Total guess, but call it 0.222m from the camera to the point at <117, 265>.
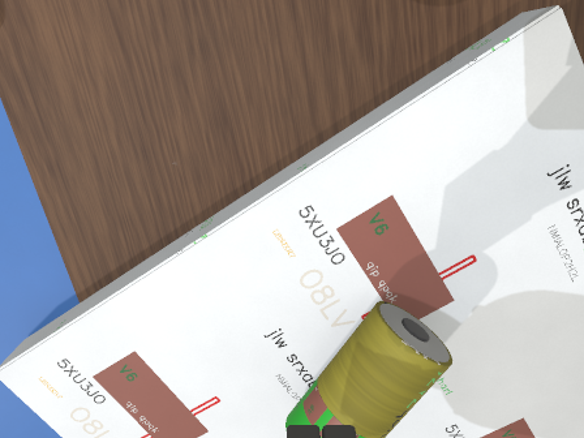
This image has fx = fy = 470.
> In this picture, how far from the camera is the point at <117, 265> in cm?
Close to 20 centimetres.
